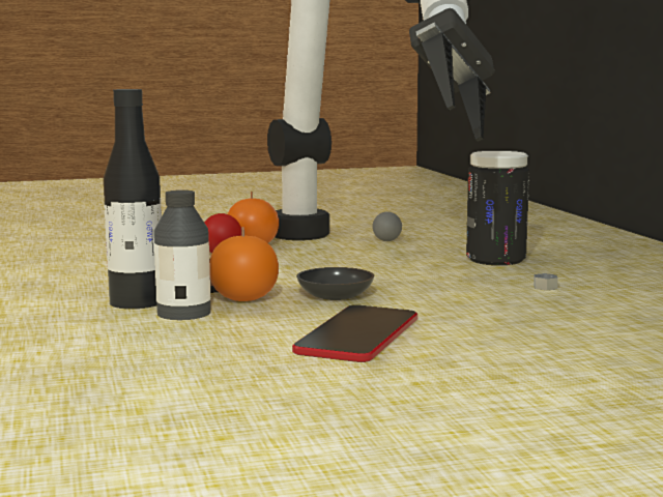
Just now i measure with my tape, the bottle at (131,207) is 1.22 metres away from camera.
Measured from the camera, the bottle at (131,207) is 1.22 metres away.
